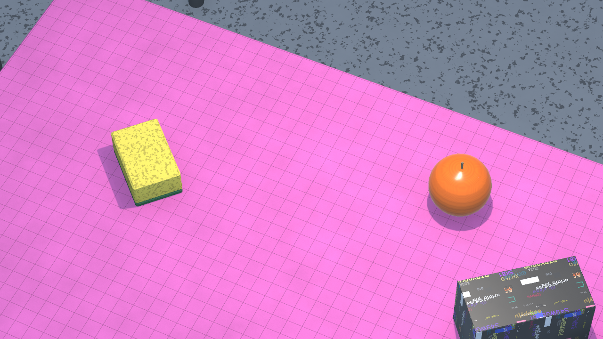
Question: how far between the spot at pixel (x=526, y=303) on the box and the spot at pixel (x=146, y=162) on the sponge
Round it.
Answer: About 0.5 meters, straight-line.

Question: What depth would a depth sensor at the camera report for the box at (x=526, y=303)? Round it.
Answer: 1.7 meters.

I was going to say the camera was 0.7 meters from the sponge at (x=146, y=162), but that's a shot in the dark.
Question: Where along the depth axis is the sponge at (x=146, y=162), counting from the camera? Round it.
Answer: Estimated at 1.8 meters.

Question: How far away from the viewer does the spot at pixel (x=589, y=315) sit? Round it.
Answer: Close to 1.7 meters.

